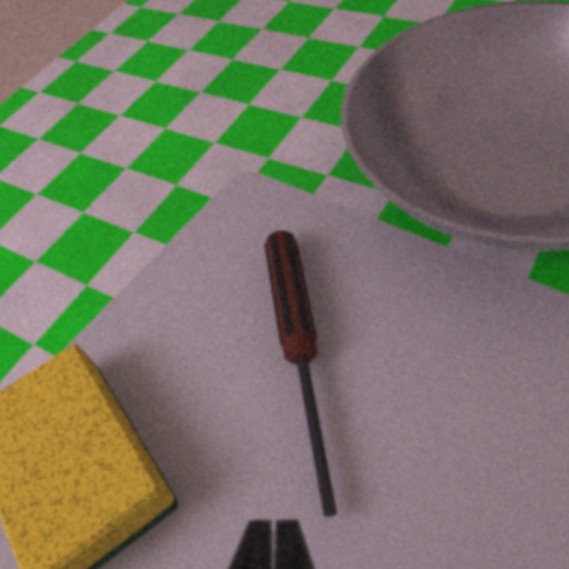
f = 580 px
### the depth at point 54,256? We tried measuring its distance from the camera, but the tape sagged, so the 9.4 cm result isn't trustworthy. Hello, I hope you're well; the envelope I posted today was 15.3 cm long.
Point 54,256 sits 34.4 cm from the camera.

